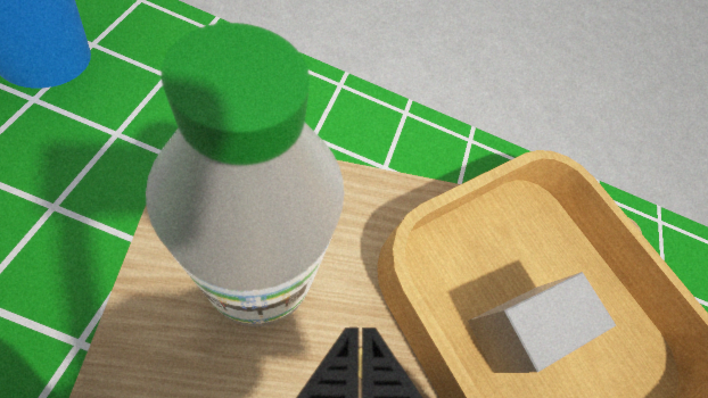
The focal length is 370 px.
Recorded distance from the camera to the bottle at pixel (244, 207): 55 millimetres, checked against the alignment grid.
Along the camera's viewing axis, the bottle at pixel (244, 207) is 55 millimetres out.
